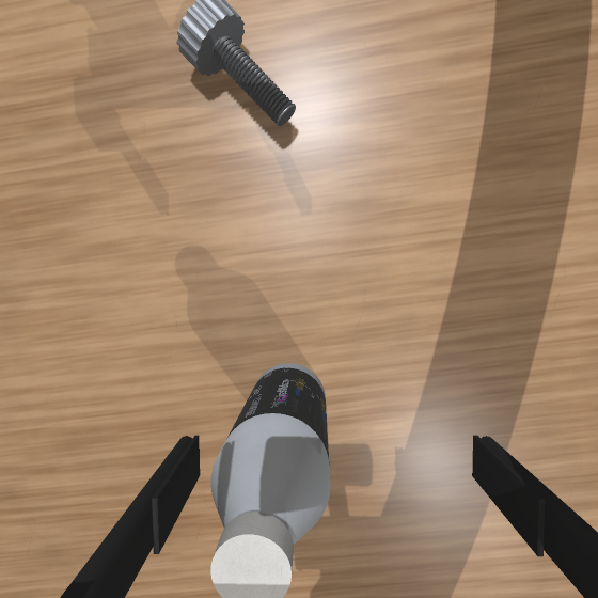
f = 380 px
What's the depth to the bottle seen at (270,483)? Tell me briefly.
168mm or so.
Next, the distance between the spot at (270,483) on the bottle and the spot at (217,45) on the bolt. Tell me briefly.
That's roughly 286mm.
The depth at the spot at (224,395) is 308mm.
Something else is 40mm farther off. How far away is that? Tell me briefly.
It works out to 348mm.
